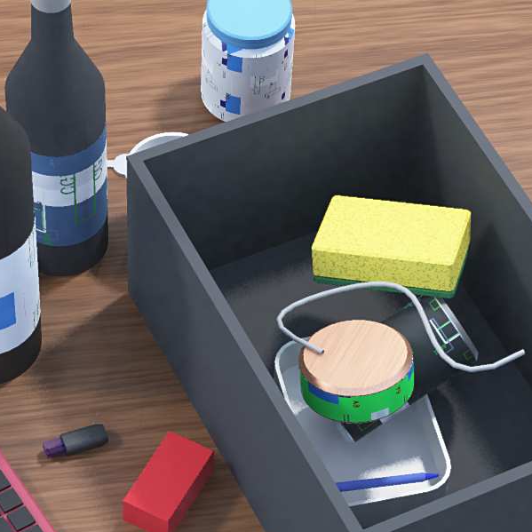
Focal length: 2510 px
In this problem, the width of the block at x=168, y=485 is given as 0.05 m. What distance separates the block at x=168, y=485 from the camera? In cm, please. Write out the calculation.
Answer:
Actual size = 5.0 cm (your figure)
Edges: (144, 469), (193, 501)
Apparent size = √((193 − 144)² + (501 − 469)²) = 59 px
Distance from the camera = focal length × actual size / apparent size = 2510 × 5.0 / 59 = 212.7 cm
